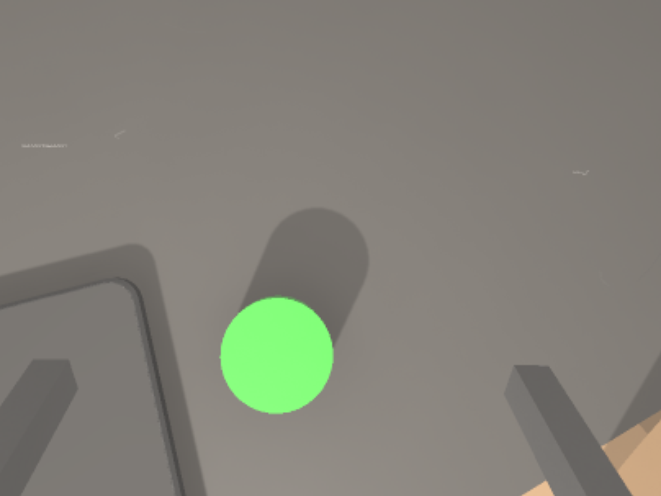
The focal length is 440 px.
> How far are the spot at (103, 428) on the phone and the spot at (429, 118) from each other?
179 millimetres
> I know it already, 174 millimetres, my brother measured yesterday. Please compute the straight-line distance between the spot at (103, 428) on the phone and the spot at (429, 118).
174 millimetres
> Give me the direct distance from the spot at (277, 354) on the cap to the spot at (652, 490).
156 millimetres
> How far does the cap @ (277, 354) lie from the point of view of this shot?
157 millimetres
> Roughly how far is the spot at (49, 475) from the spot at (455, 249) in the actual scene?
173 millimetres
